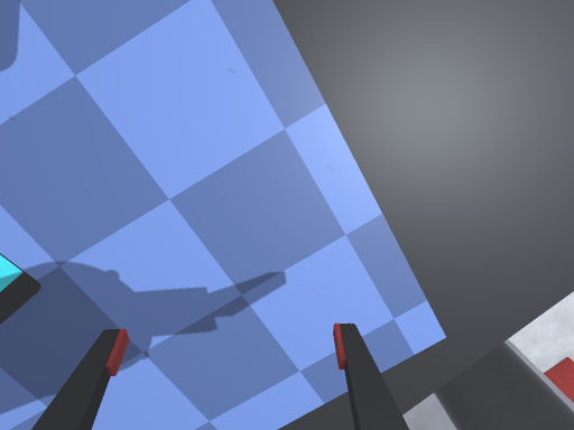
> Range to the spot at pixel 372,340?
around 19 cm
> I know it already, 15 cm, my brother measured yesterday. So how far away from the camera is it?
15 cm
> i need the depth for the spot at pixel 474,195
around 13.4 cm
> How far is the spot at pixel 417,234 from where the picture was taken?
around 13.7 cm
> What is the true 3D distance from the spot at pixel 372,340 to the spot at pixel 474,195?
around 6.7 cm
